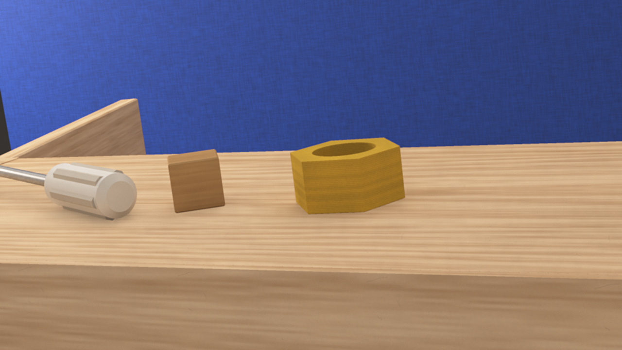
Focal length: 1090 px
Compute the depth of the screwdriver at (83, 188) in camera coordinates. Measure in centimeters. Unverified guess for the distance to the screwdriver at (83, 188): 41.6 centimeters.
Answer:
The camera sees the screwdriver at (83, 188) at a depth of 44.3 centimeters.
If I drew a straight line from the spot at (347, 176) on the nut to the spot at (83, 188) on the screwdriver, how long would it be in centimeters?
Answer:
The Euclidean distance from the spot at (347, 176) on the nut to the spot at (83, 188) on the screwdriver measures 11.3 centimeters.
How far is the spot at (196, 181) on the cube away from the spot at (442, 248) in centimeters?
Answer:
The segment joining the spot at (196, 181) on the cube and the spot at (442, 248) has a length of 12.8 centimeters.
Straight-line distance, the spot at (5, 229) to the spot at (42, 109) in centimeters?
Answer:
Straight-line distance, the spot at (5, 229) to the spot at (42, 109): 82.5 centimeters.
